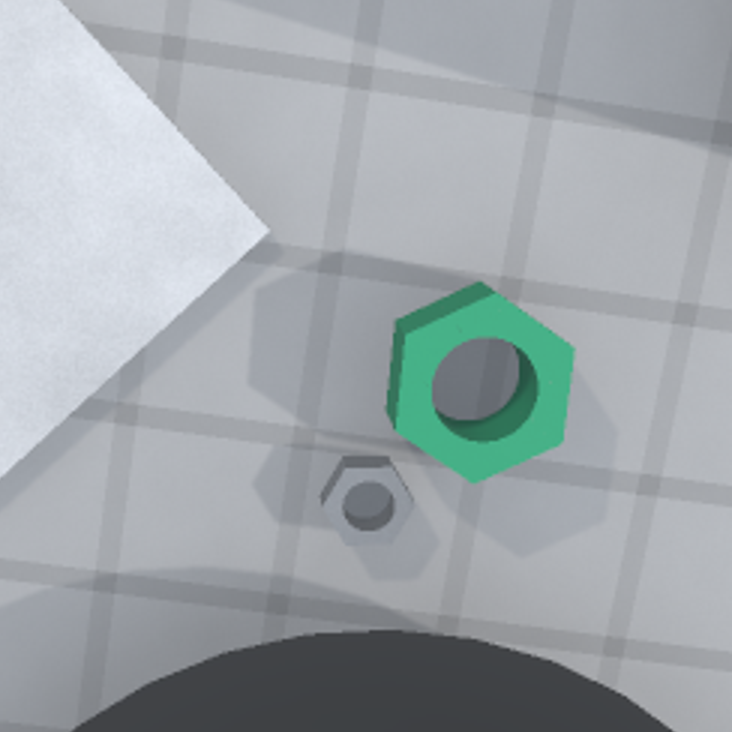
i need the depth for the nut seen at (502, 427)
Around 24.9 cm.
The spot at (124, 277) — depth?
Maybe 24.3 cm.
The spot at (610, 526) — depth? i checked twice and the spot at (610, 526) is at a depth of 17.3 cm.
It's 17.3 cm away.
